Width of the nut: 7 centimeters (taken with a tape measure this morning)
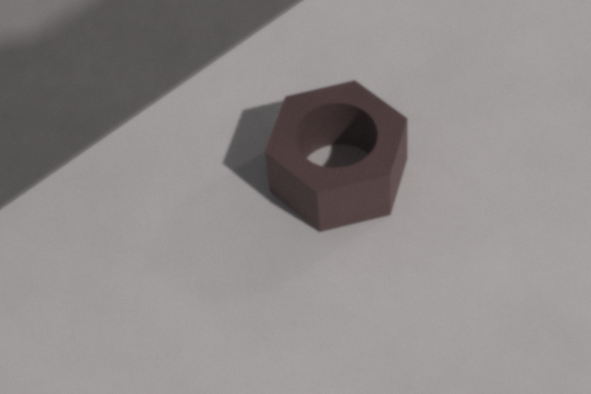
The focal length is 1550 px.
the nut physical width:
7 centimeters
